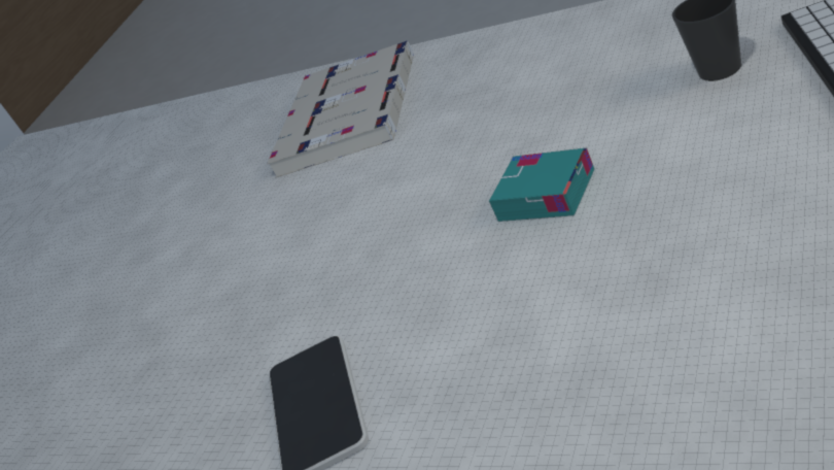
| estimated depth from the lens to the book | 1251 mm |
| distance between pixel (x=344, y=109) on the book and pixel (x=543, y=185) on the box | 430 mm |
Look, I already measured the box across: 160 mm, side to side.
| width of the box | 160 mm |
